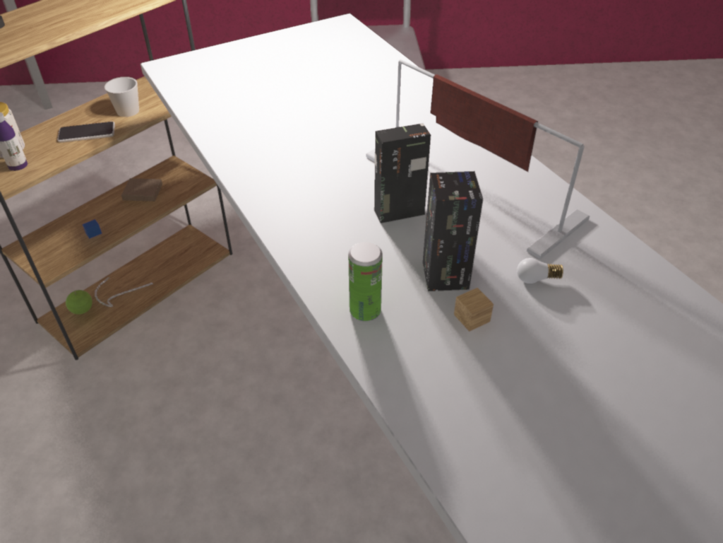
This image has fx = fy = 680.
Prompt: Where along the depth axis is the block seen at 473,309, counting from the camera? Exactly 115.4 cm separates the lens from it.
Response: 115.4 cm

